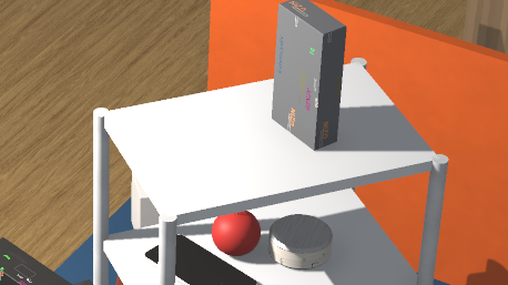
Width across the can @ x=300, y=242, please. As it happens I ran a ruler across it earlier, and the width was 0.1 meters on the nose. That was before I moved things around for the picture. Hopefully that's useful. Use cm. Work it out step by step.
True size ≈ 10.0 cm (as stated)
Answer: 10.0 cm
